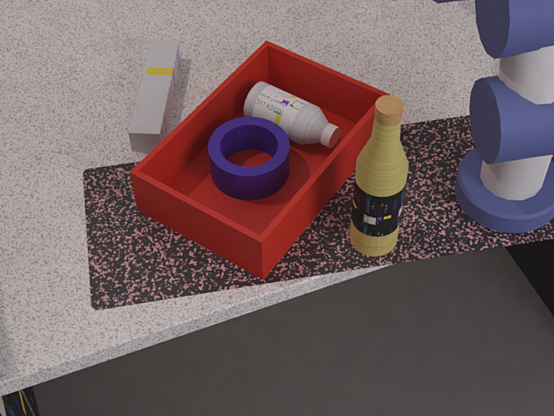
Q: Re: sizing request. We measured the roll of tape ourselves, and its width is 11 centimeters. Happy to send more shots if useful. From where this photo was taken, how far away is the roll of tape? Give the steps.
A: Actual size = 11.0 cm (given)
Endpoints: (209, 158), (289, 158)
Apparent size = 289 − 209 = 80 px
Focal length ≈ 890 px
Distance from the camera = focal length × actual size / apparent size = 890 × 11.0 / 80 = 122.4 cm
